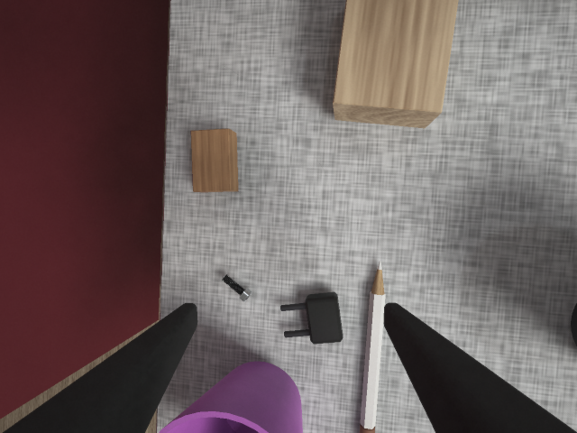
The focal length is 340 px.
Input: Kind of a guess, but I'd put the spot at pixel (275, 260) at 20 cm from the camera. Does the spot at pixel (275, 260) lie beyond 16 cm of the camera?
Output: yes
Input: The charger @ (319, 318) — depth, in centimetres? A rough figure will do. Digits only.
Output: 23
